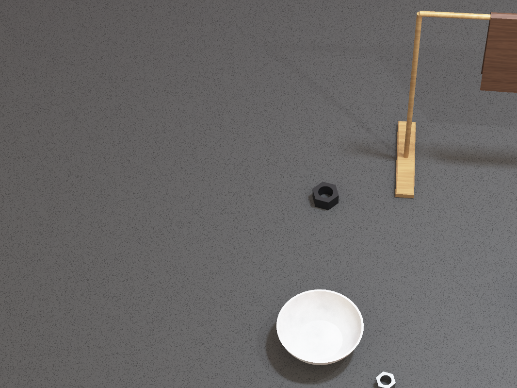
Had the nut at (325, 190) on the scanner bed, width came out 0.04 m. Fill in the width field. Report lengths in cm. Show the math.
Physical size ≈ 4.0 cm (given)
Answer: 4.0 cm
